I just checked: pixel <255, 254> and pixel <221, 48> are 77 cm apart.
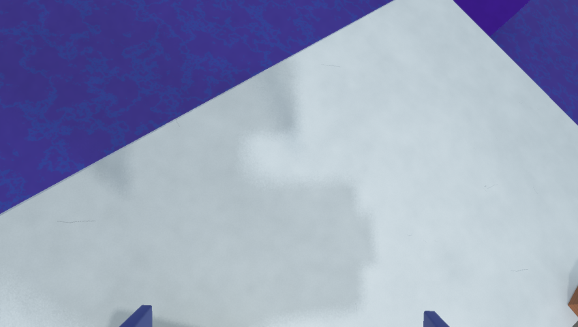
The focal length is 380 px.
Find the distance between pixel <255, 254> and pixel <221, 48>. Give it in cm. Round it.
77
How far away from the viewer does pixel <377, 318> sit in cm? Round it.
22
